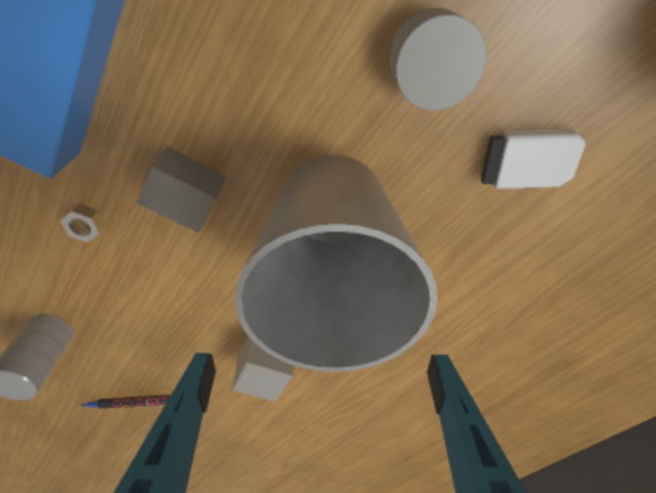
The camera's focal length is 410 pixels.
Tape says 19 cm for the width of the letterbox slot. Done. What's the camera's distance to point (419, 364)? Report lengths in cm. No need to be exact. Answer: 34 cm.
